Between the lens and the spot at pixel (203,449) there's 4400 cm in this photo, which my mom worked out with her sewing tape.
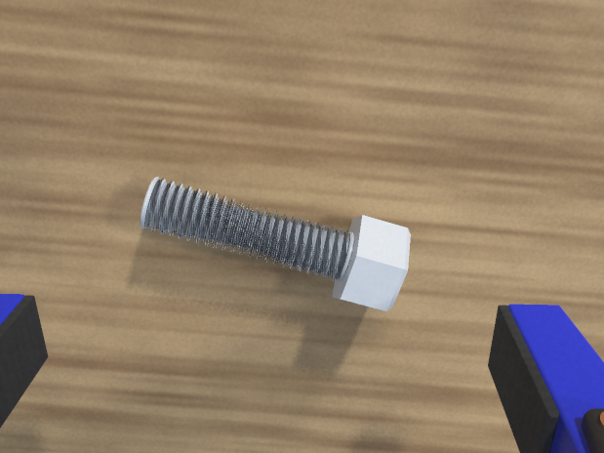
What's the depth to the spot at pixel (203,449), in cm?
About 17 cm, going by the photo. Is 4400 cm a typo?
